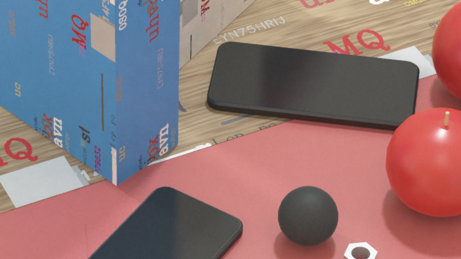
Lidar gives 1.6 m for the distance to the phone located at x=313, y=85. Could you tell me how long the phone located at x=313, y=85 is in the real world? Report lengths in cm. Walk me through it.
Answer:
Distance ≈ 160.0 cm (from the question)
Edge pixels: (211, 74), (416, 97)
Size in pixels = √((416 - 211)² + (97 - 74)²) = 206 px
Focal length ≈ 2200 px
Real size = distance × size in pixels / focal length = 160.0 × 206 / 2200 = 15.0 cm
